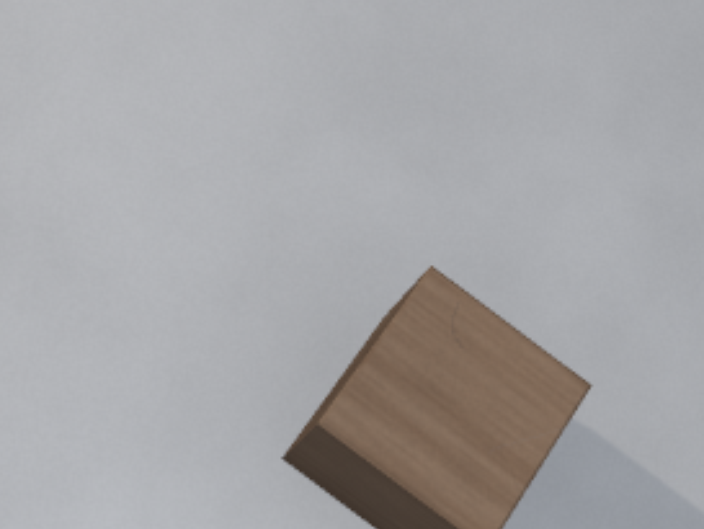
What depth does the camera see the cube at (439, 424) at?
0.213m
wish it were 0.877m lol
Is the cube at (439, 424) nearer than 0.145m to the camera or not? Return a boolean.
False
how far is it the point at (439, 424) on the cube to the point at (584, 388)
0.025m
